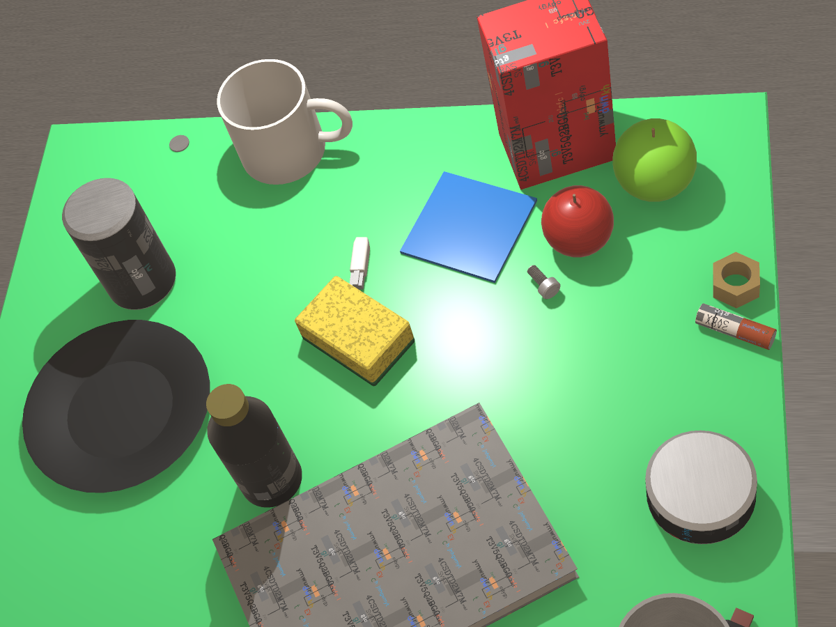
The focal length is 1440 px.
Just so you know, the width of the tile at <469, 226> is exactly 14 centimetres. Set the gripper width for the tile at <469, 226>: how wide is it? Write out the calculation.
True size ≈ 14.0 cm (as stated)
No estimate is needed, so the answer is 14.0 cm.
